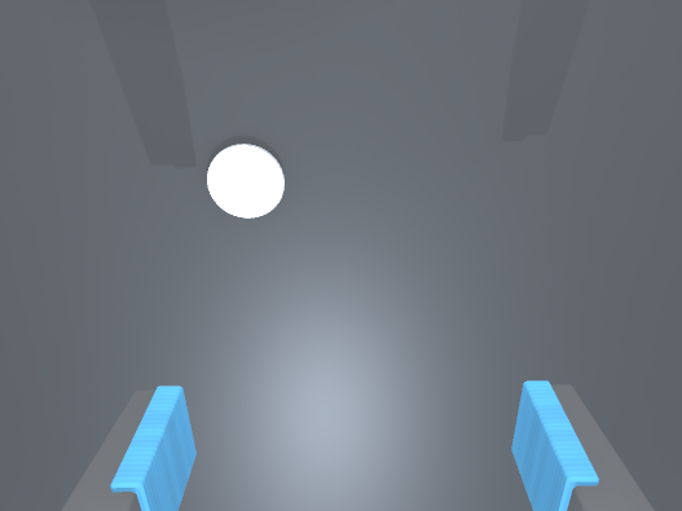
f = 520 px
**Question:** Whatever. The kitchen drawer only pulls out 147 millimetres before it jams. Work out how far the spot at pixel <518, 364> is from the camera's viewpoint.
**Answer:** around 176 millimetres

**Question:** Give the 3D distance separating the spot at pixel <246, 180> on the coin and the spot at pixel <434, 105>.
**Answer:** around 53 millimetres

